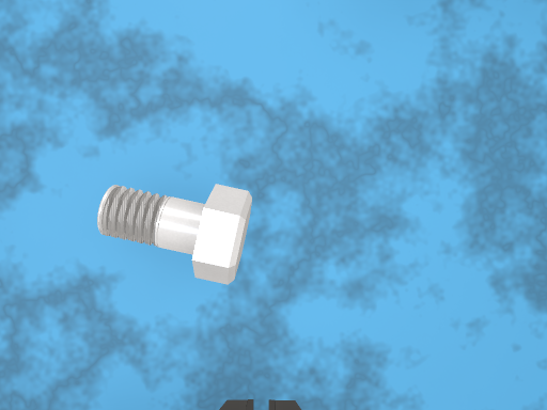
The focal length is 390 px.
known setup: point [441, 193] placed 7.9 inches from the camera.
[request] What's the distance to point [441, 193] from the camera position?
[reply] 7.9 inches
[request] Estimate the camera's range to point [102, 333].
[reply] 7.9 inches
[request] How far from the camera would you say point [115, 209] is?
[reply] 6.8 inches
